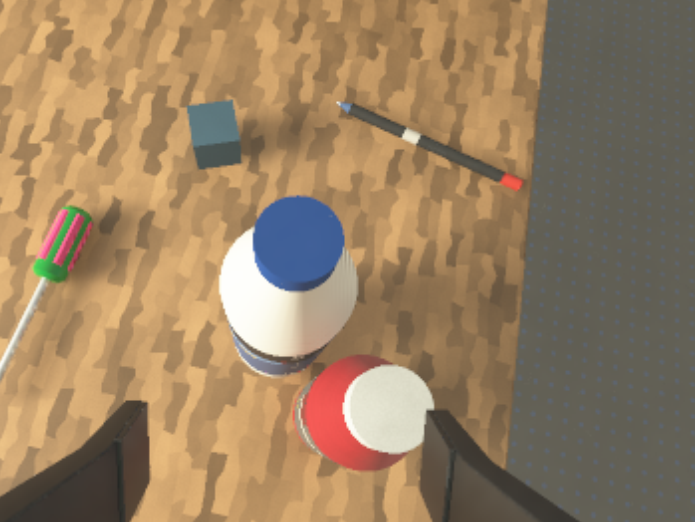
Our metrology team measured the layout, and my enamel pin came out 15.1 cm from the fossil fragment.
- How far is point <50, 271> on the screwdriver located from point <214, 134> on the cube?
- Roughly 13.7 cm.
